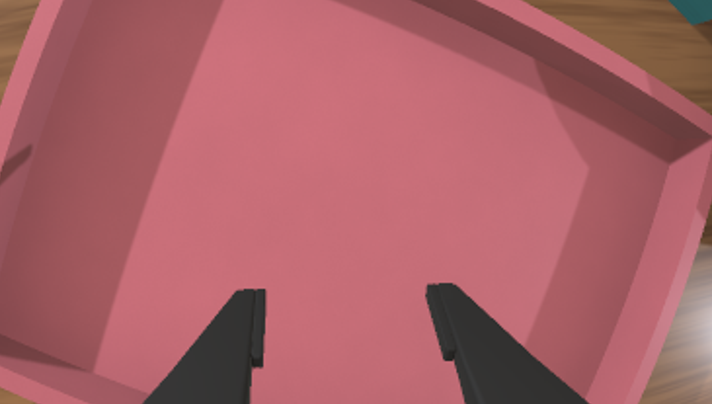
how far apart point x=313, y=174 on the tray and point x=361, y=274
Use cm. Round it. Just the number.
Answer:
4
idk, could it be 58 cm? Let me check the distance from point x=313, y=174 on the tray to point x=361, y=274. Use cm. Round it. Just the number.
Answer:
4
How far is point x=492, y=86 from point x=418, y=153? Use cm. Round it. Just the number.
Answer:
4
